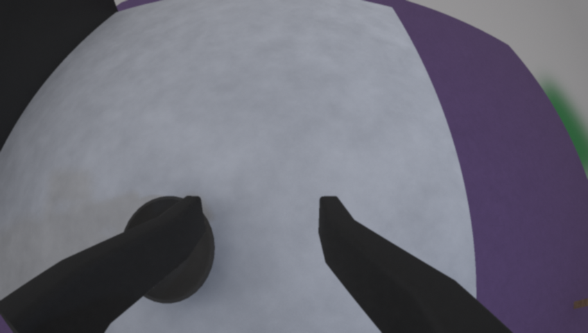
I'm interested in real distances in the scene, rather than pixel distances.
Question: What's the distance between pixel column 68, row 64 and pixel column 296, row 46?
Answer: 62.3 cm

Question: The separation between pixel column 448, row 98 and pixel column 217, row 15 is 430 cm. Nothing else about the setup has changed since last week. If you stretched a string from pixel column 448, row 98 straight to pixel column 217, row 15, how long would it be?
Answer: I get 430 cm.

